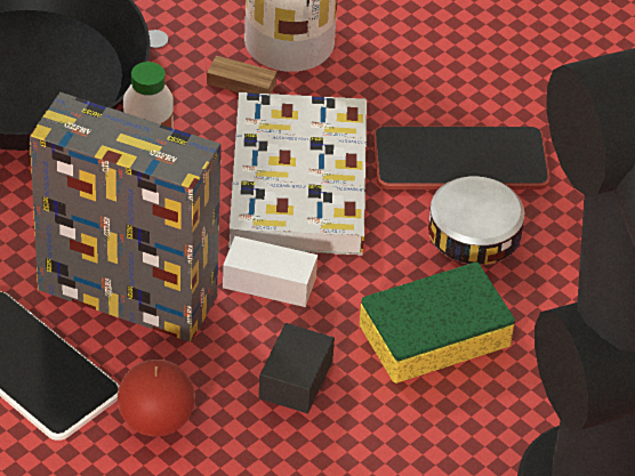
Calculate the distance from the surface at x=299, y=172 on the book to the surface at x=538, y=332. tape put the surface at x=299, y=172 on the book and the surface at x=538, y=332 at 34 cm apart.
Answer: 34 cm
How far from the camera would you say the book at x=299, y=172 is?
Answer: about 187 cm
